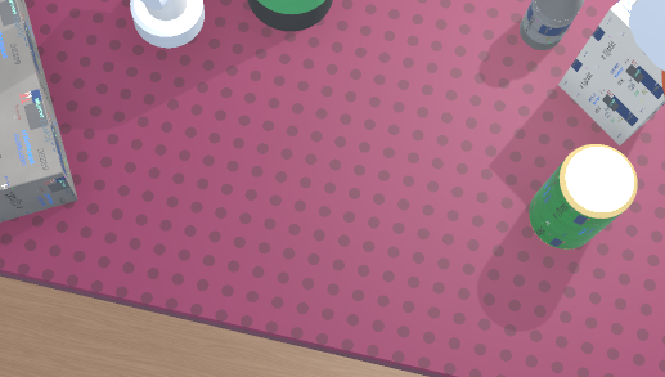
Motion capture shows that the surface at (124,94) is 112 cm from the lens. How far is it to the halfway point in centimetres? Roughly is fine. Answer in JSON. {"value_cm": 56}
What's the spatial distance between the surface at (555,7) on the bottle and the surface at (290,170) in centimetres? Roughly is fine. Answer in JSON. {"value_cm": 29}
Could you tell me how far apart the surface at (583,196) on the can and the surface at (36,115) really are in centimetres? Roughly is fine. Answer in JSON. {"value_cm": 49}
